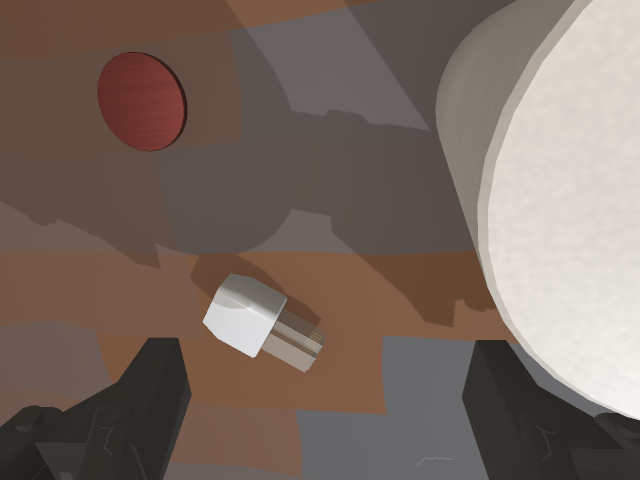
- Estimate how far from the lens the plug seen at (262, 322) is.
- 118 mm.
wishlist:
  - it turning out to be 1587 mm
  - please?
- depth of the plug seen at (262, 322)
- 118 mm.
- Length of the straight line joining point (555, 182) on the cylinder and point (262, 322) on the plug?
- 96 mm.
